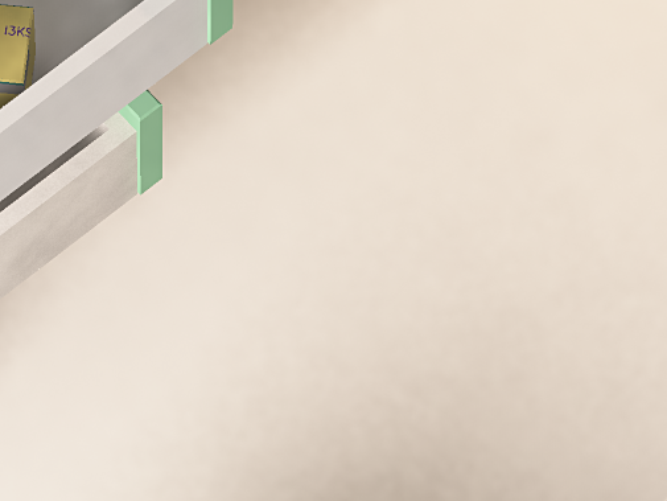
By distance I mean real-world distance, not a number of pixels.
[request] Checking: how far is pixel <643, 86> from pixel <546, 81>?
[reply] about 4cm
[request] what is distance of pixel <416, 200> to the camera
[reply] about 255cm
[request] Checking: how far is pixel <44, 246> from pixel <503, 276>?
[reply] about 24cm
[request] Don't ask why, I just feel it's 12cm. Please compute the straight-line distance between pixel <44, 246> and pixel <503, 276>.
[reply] about 24cm
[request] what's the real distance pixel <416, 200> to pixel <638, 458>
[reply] about 15cm
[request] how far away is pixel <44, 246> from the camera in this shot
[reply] about 240cm
